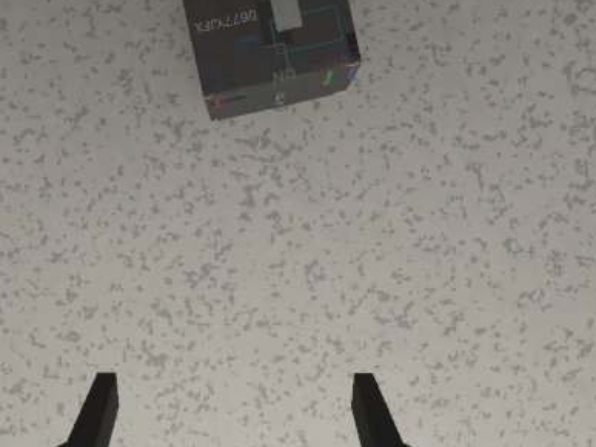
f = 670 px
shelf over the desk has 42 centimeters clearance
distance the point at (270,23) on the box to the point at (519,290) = 19 centimeters
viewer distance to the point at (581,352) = 36 centimeters
